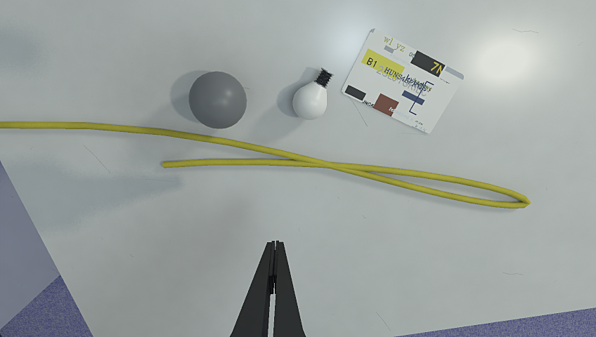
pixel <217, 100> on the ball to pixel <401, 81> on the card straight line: 14.7 centimeters
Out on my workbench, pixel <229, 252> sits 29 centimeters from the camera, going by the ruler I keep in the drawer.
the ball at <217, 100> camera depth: 20.5 centimeters
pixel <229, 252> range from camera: 29 centimeters
